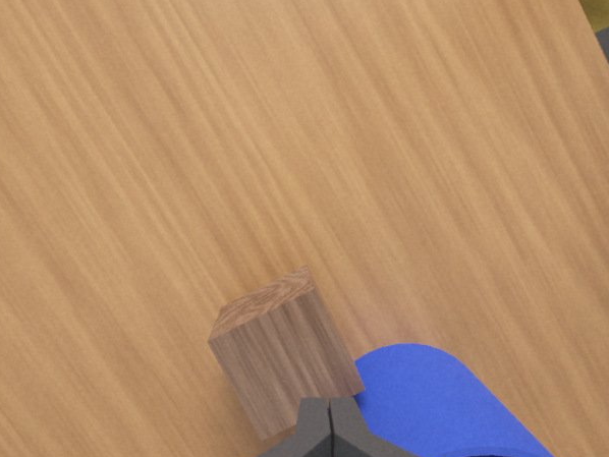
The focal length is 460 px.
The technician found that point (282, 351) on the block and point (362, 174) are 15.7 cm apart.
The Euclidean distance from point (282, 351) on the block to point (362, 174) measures 15.7 cm.
